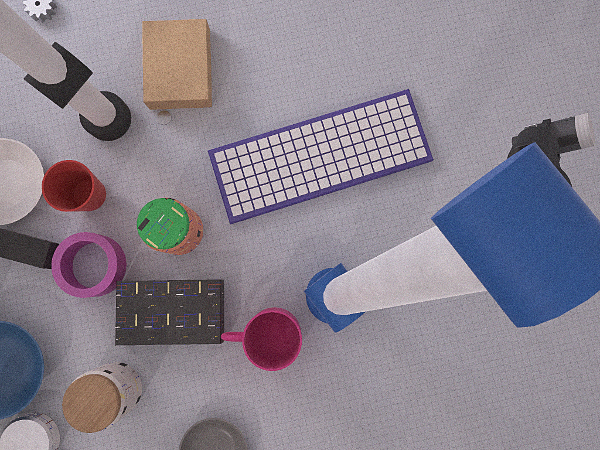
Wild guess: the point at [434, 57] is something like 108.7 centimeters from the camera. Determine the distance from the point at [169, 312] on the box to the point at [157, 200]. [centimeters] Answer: ~18.7 cm
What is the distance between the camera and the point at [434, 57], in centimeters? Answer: ~95.2 cm
